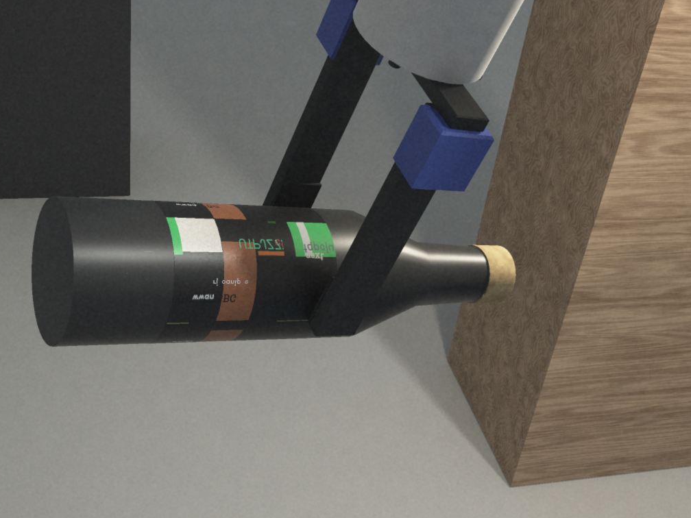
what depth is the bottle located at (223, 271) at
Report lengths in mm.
409 millimetres.
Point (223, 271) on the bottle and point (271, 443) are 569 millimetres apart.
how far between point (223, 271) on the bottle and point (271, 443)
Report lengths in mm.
569 millimetres.
